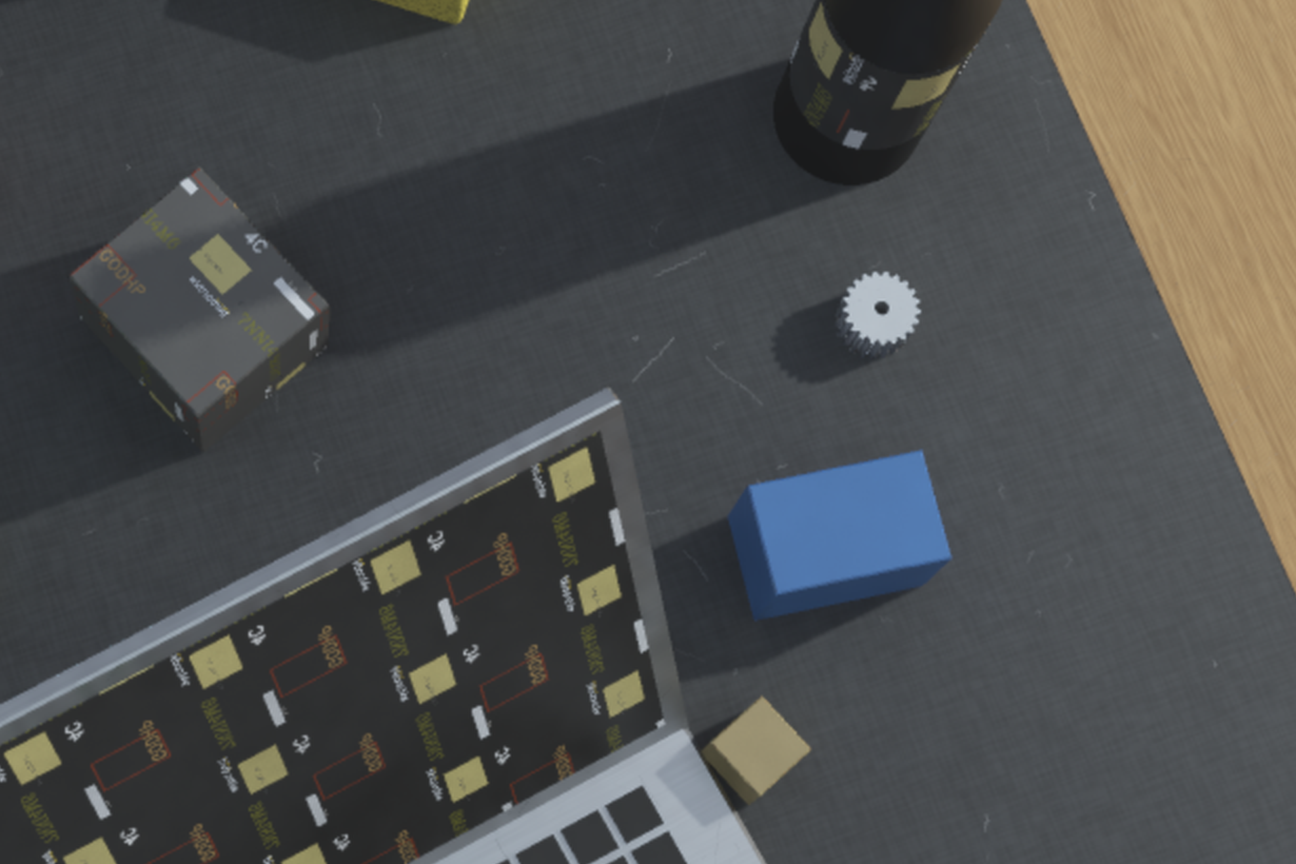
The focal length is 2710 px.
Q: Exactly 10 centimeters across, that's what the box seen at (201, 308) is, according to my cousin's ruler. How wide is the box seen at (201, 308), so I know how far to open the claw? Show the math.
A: Real size = 10.0 cm (given)
There's nothing to calculate: the width is 10.0 cm.
